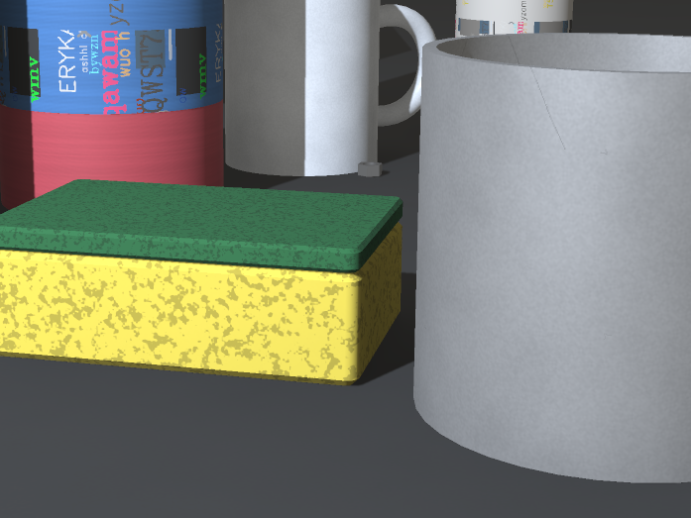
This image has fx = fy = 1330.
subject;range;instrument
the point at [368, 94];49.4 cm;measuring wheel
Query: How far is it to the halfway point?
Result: 24.7 cm
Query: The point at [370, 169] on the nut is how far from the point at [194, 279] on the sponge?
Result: roughly 22.2 cm
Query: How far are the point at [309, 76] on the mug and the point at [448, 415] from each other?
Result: roughly 25.5 cm
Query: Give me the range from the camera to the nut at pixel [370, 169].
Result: roughly 48.6 cm
